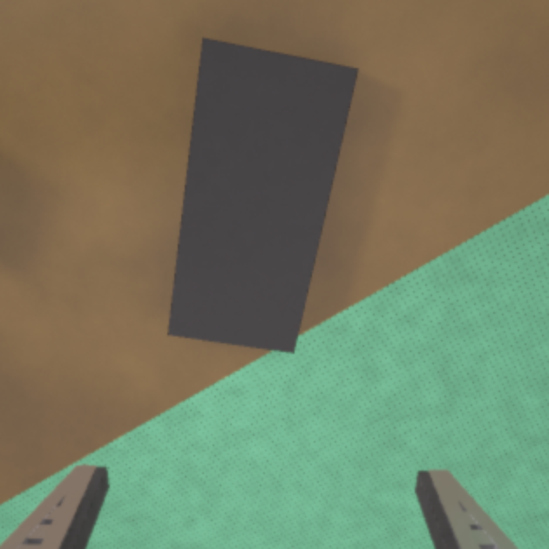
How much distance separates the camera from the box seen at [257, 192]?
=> 12.6 inches
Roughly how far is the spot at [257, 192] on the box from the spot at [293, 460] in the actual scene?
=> 49.8 inches
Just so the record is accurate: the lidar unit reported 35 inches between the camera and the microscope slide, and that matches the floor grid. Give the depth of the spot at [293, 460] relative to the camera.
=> 57.5 inches
